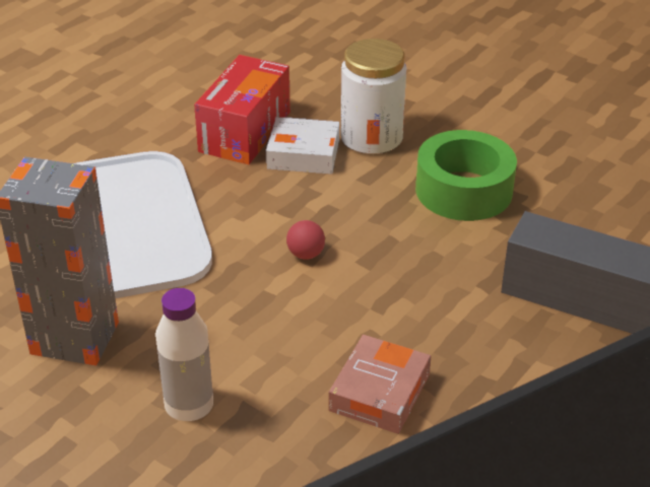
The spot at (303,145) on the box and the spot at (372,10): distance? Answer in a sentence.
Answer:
The spot at (303,145) on the box and the spot at (372,10) are 15.5 inches apart.
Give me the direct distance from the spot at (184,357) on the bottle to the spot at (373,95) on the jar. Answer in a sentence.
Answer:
The 3D distance between the spot at (184,357) on the bottle and the spot at (373,95) on the jar comes to 18.3 inches.
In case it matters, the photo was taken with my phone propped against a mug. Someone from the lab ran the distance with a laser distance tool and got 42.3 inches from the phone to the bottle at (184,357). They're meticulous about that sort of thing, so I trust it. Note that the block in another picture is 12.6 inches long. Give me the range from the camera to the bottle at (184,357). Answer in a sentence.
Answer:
Relative to the camera, the bottle at (184,357) sits at a depth of 42.3 inches.
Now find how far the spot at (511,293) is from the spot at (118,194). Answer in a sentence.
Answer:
Going straight from the spot at (118,194) to the spot at (511,293) covers 18.6 inches.
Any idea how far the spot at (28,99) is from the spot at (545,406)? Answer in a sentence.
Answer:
The straight-line distance between the spot at (28,99) and the spot at (545,406) is 43.3 inches.
